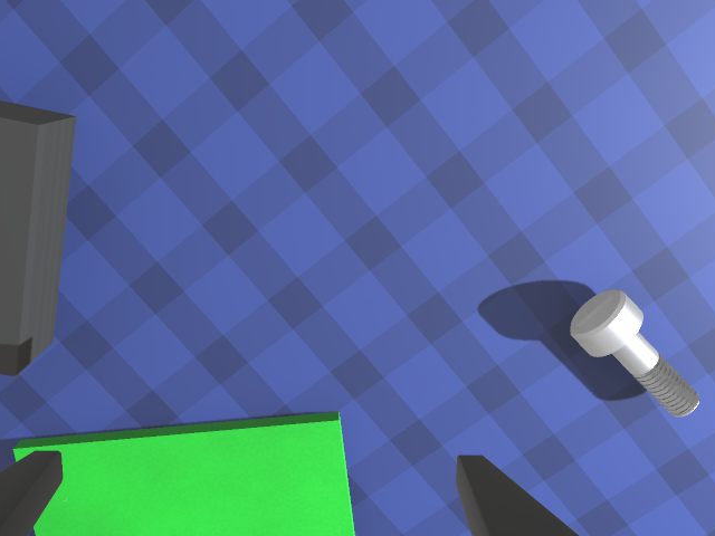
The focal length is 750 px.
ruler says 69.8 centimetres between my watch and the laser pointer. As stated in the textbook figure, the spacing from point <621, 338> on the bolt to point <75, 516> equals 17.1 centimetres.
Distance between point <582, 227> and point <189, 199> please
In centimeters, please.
Approx. 11 centimetres.

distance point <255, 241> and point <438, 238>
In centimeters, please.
Approx. 5.2 centimetres.

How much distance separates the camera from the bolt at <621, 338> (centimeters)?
Approx. 20 centimetres.

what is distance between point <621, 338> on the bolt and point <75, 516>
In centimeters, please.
17.1 centimetres.

